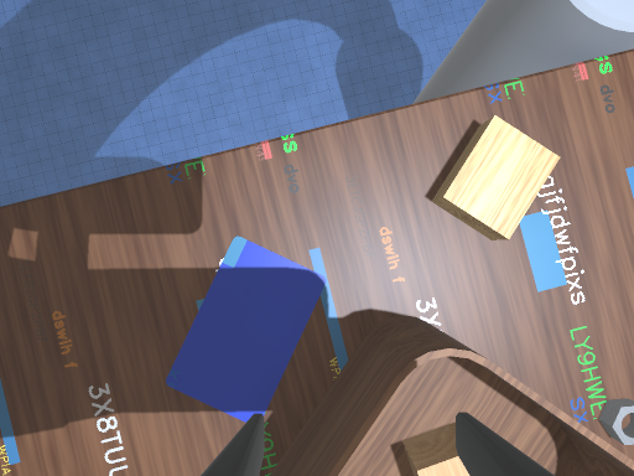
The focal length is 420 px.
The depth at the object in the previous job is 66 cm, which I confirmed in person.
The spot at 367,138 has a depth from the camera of 22.5 cm.
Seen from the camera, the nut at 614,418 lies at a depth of 21.4 cm.
